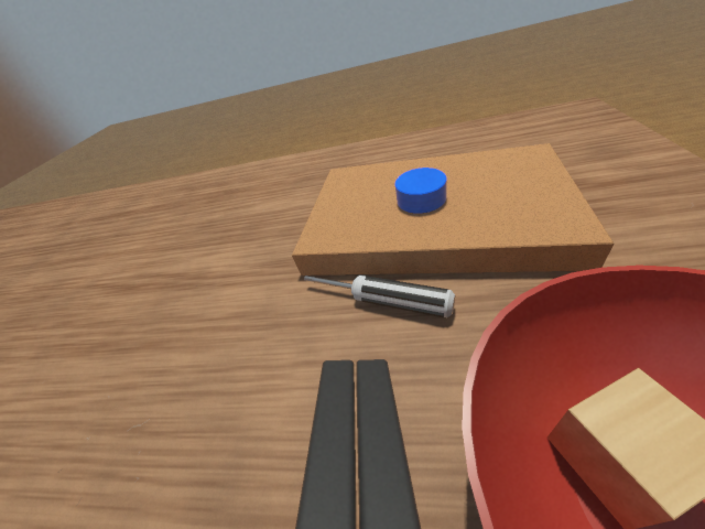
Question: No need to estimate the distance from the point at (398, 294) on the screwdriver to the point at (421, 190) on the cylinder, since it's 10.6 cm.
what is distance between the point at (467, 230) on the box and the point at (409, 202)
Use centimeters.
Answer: I get 6.1 cm.

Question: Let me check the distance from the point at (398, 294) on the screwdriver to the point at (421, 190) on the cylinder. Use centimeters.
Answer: It's 10.6 cm, as stated.

